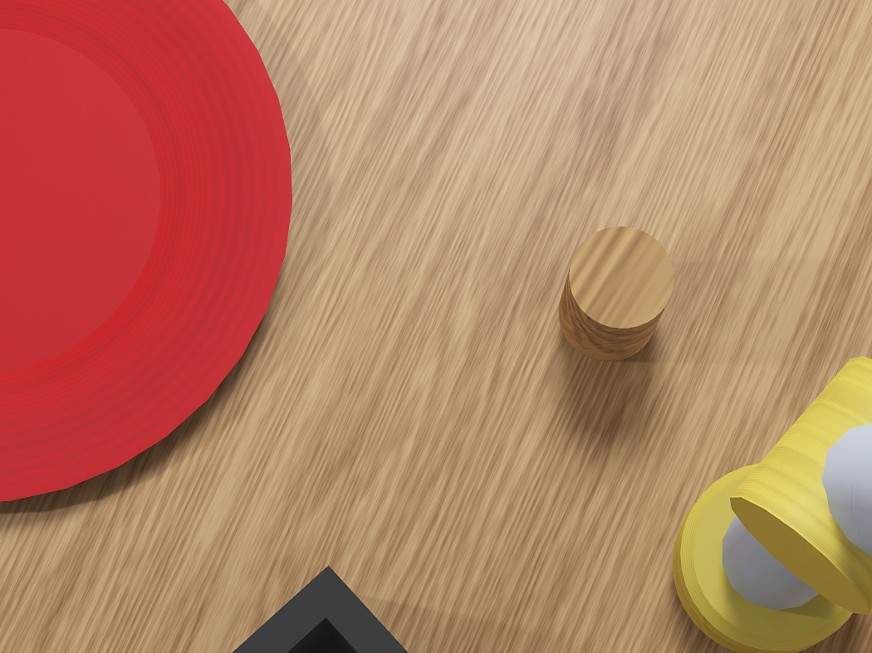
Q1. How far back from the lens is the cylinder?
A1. 916 millimeters

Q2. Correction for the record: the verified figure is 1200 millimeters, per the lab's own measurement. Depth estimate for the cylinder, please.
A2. 1200 millimeters

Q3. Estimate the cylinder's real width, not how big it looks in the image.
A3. 48 millimeters

